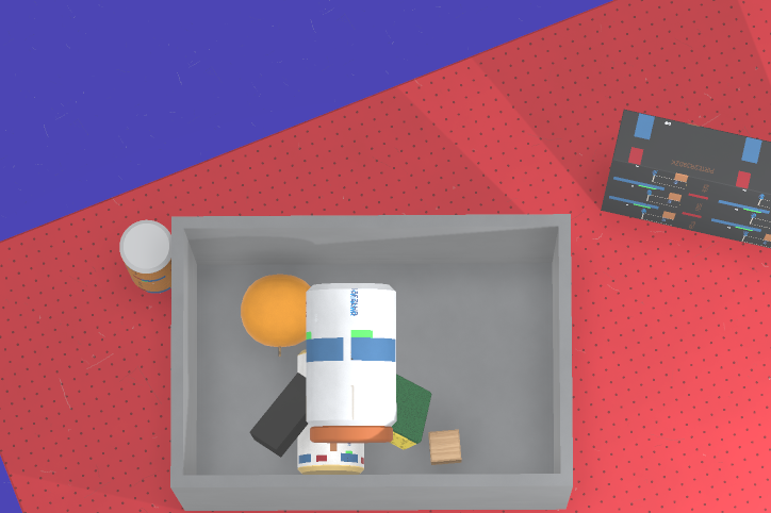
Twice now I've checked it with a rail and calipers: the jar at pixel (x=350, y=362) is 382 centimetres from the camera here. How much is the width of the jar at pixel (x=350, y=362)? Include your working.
Distance from the camera: about 382.0 cm (your figure)
Opposite edges: (306, 362), (395, 362)
Span in the image = 395 - 306 = 89 px
Focal length: about 4050 px
Actual span = distance from the camera * span in the image / focal length = 382.0 * 89 / 4050 = 8.4 cm
